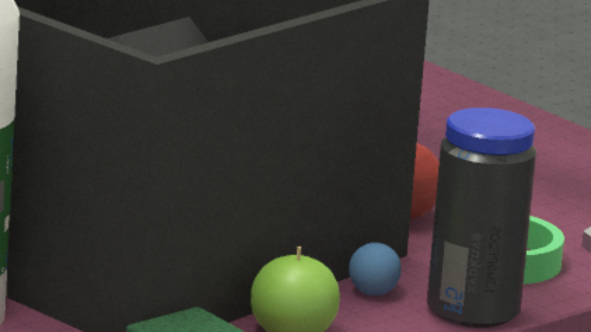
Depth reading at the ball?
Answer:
roughly 2.37 metres
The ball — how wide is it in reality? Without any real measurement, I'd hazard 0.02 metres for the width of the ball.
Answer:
roughly 0.04 metres
